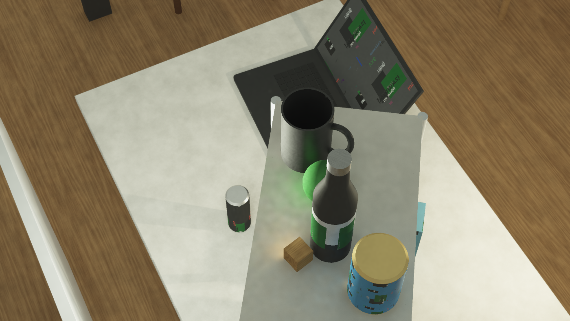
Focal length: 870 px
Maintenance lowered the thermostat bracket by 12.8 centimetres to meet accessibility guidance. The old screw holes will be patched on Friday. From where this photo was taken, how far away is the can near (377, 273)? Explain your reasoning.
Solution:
Real span ≈ 7.1 cm
Endpoints: (350, 268), (404, 279)
Span in the image = √((404 − 350)² + (279 − 268)²) = 55 px
Distance from the camera = focal length × real span / span in the image = 870 × 7.1 / 55 = 112.3 cm
